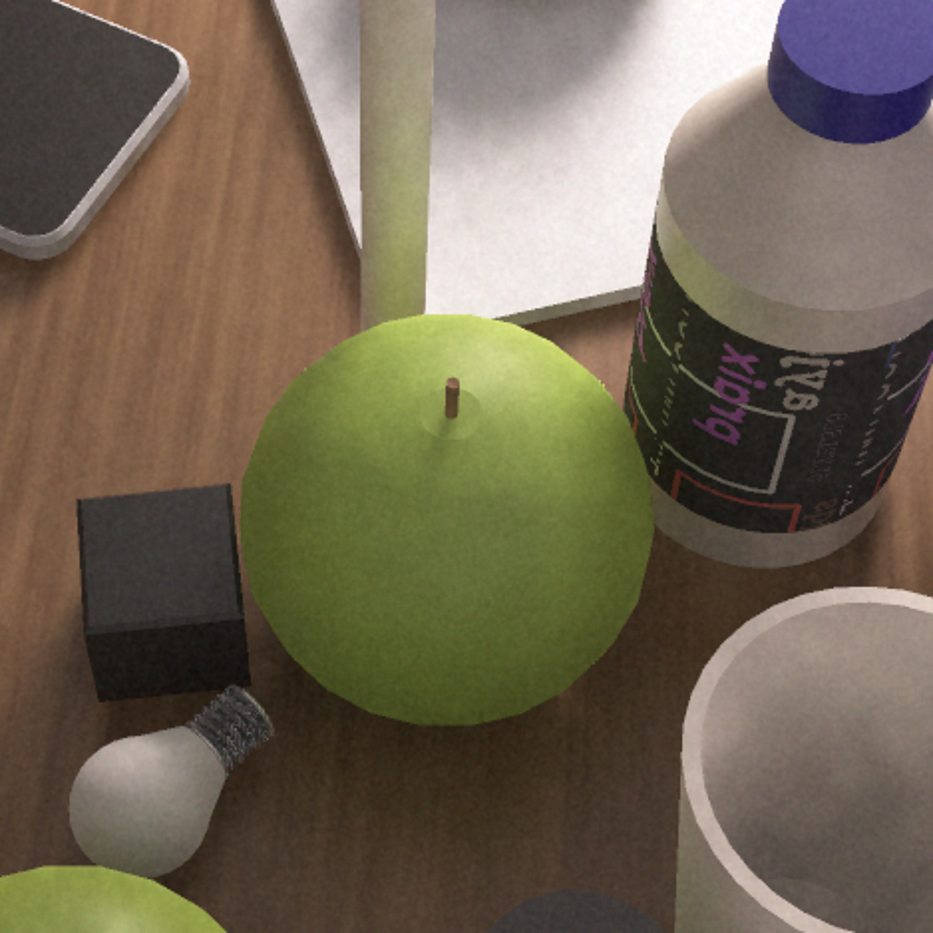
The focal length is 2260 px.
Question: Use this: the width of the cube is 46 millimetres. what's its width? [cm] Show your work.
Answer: Physical span = 4.6 cm (your figure)
So the width is 4.6 cm.
